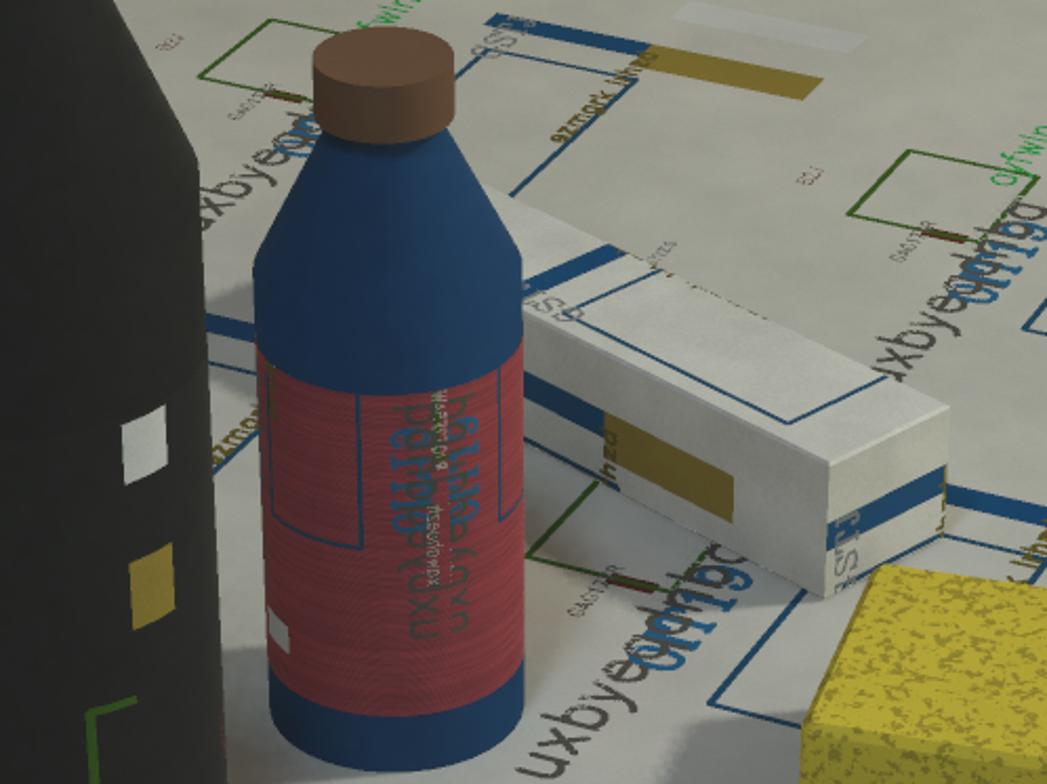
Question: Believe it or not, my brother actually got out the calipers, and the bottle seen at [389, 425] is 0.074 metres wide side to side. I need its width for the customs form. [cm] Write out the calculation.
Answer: Real size: about 7.4 cm (from the question)
No estimate is needed, so the answer is 7.4 cm.
